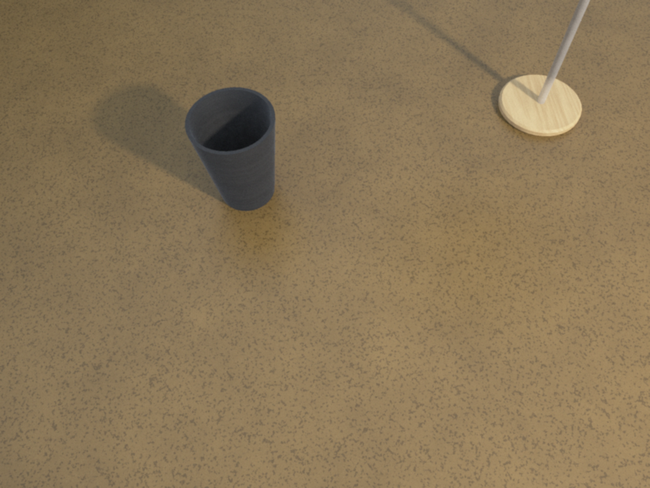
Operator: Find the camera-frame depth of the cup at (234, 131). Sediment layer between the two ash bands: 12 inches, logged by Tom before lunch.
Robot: 17.6 inches
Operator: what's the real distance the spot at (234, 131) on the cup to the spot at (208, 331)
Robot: 6.6 inches
